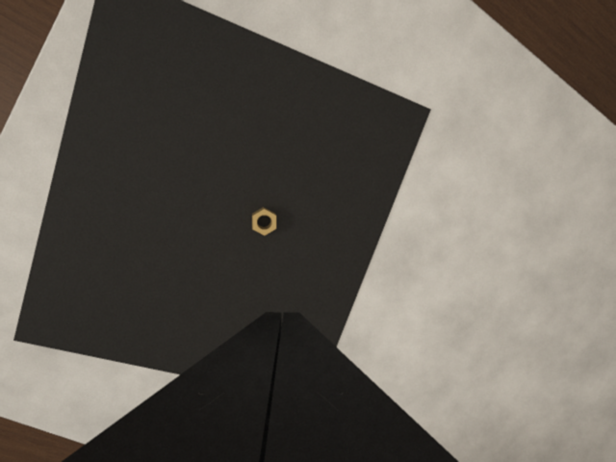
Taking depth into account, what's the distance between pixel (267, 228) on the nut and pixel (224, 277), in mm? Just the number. 58
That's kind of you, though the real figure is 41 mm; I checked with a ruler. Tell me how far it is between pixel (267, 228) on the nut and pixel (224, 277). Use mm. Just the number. 41
